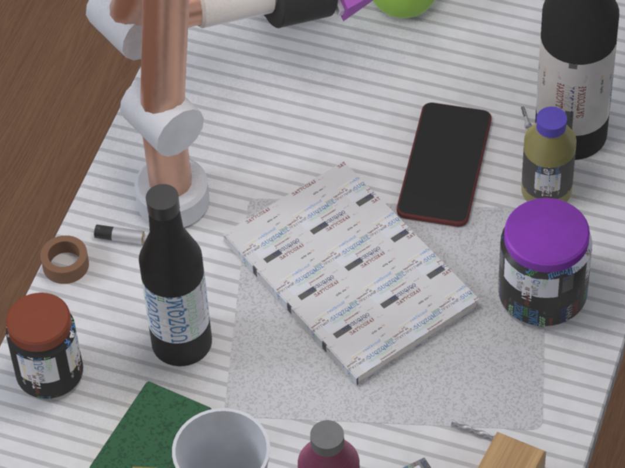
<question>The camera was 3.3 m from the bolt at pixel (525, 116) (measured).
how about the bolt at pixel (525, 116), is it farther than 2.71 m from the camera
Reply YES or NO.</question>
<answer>YES</answer>
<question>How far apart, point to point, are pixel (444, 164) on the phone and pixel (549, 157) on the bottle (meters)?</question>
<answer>0.18</answer>
